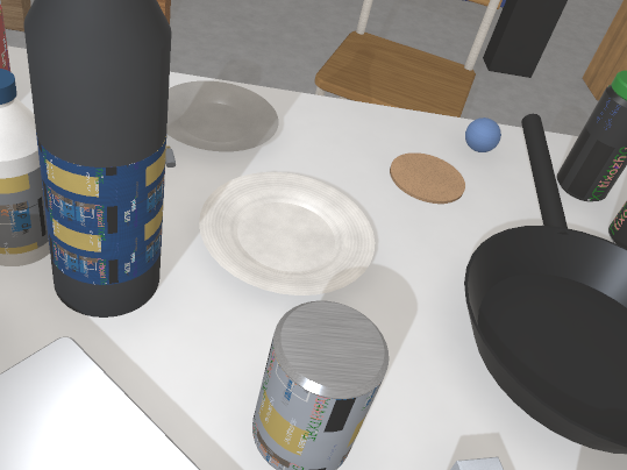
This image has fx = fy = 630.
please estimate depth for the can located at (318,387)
0.374m
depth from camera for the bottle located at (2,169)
0.459m
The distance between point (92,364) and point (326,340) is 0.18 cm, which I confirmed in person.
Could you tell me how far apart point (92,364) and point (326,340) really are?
I think there's been a mix-up: it looks like 0.185m, not 0.18 cm.
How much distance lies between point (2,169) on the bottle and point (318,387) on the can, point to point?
0.284m
